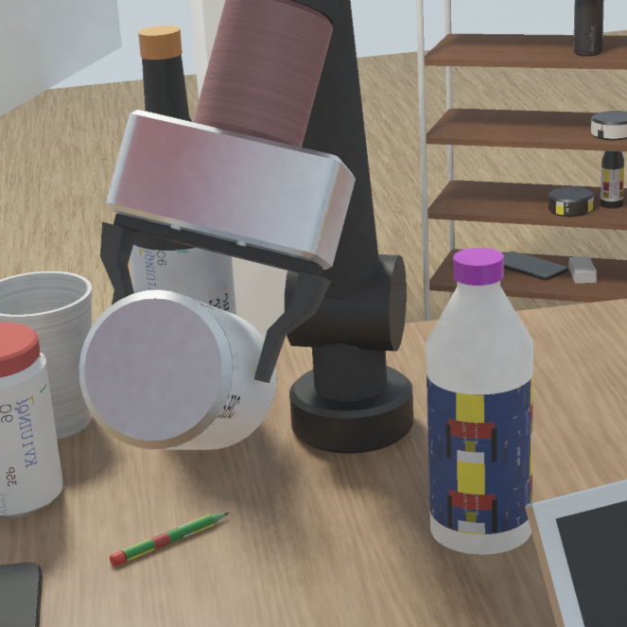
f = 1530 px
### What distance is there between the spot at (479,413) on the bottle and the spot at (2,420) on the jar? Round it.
32 centimeters

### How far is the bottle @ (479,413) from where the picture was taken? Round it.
94 centimeters

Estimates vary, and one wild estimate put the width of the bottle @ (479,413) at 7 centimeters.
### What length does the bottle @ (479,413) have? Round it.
20 centimeters

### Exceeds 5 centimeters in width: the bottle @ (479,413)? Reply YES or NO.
YES

